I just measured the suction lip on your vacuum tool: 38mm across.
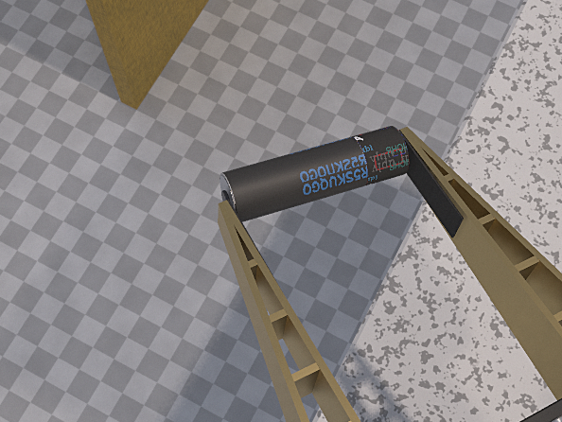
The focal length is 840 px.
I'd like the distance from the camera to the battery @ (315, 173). 285mm
